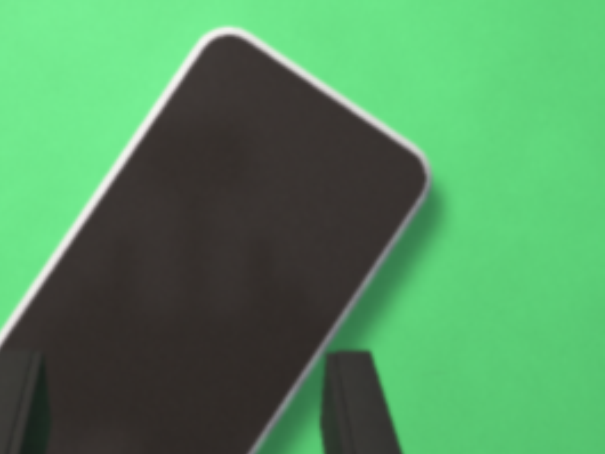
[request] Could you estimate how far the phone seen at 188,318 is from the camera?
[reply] ~23.1 centimeters
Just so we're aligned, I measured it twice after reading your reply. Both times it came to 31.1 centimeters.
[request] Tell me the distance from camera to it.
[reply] 31.1 centimeters
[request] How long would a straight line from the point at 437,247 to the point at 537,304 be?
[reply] ~4.2 centimeters
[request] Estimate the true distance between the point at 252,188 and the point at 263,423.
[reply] ~8.2 centimeters
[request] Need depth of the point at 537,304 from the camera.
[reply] ~33.7 centimeters
